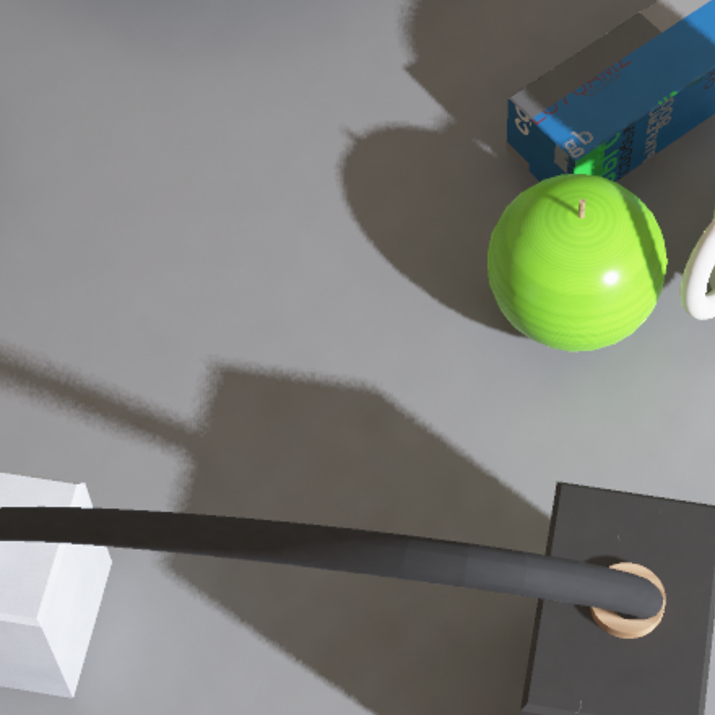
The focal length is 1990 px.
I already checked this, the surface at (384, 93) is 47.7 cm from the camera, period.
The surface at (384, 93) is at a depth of 47.7 cm.
